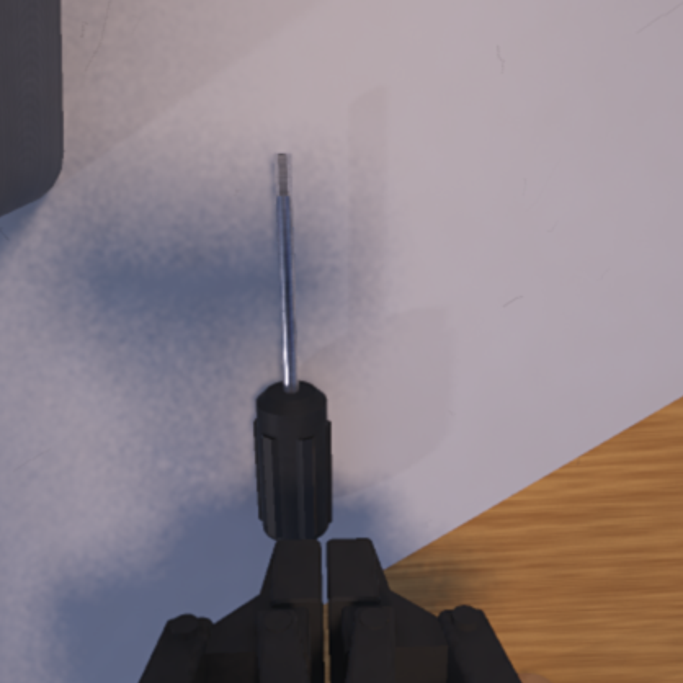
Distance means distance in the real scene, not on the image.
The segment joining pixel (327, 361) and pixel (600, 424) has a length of 85mm.
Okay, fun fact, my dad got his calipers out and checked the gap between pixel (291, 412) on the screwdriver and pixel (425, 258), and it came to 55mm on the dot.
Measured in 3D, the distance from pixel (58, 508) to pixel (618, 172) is 188mm.
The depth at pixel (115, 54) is 171mm.
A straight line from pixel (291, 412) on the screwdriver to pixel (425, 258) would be 55mm long.
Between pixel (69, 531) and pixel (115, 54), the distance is 141mm.
